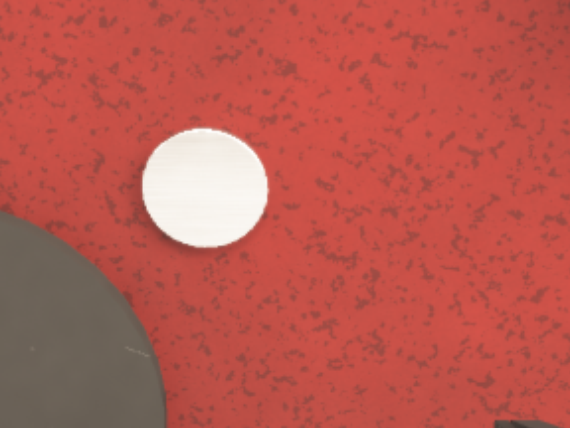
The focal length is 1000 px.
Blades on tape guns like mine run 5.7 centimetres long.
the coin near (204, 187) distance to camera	18.1 centimetres
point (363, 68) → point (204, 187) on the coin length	3.5 centimetres
